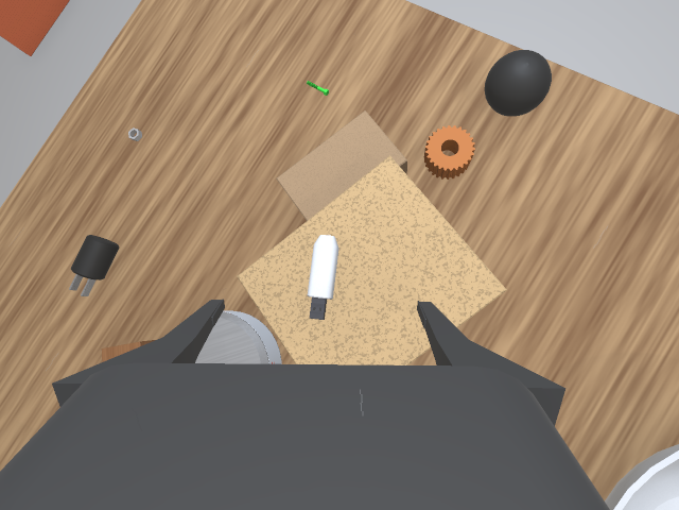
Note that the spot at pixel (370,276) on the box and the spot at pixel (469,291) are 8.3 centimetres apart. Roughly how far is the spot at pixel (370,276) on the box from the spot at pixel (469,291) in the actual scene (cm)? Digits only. 8.3
